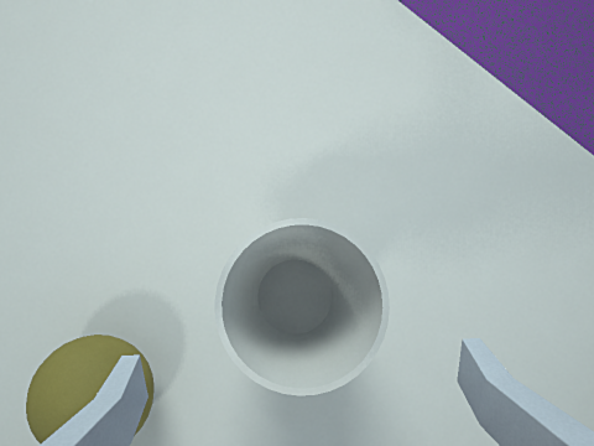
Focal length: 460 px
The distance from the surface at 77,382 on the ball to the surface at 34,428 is 1.3 in.
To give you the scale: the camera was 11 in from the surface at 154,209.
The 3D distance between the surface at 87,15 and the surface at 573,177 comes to 12.9 in.
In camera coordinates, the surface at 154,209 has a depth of 11 in.
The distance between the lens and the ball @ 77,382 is 8.3 in.
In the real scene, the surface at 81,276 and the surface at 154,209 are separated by 2.3 in, point to point.
